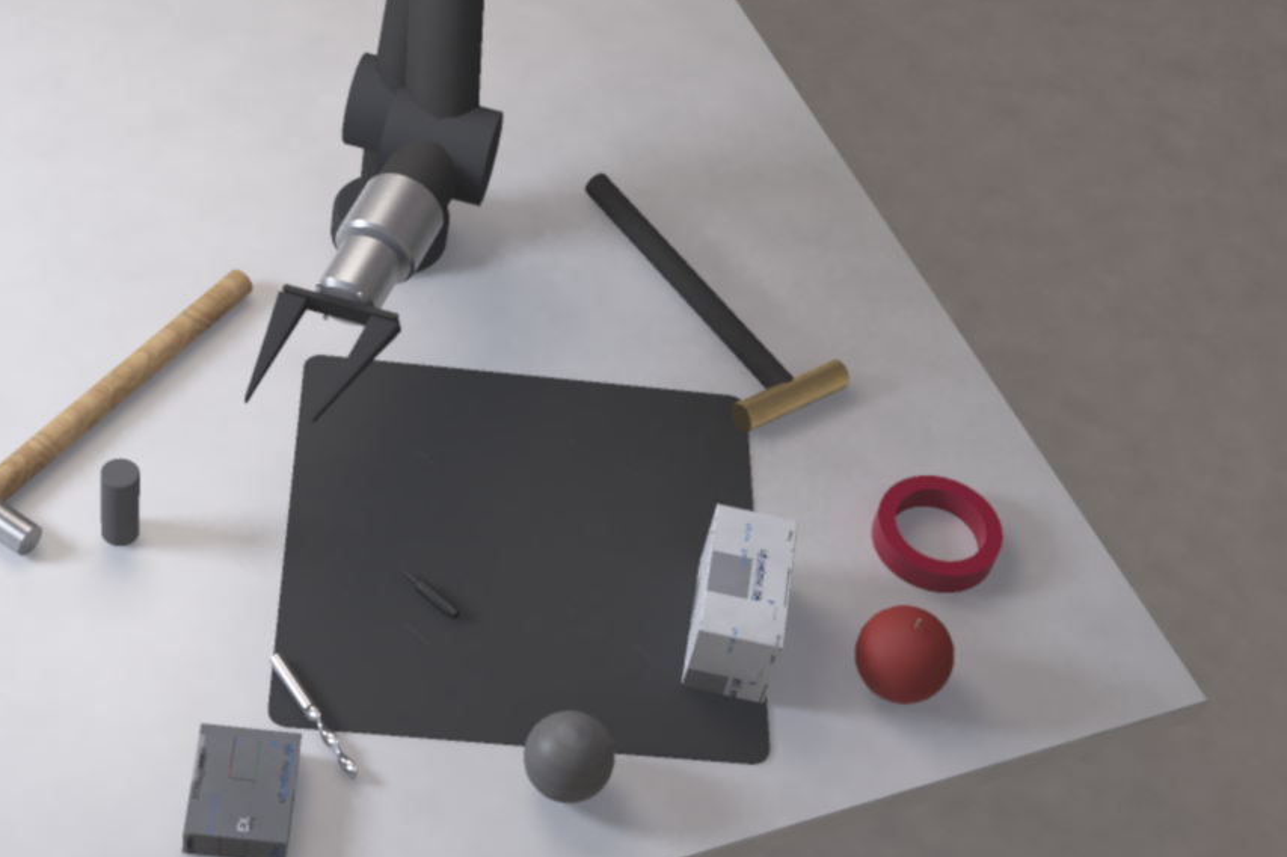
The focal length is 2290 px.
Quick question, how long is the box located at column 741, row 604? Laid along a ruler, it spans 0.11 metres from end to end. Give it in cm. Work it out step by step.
True size ≈ 11.0 cm (given)
Answer: 11.0 cm
